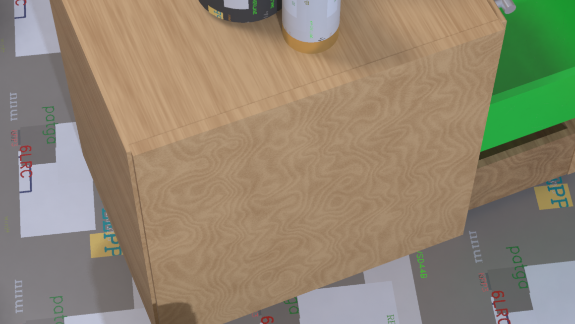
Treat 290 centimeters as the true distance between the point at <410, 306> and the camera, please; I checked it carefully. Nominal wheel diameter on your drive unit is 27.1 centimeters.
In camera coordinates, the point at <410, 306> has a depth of 290 centimeters.
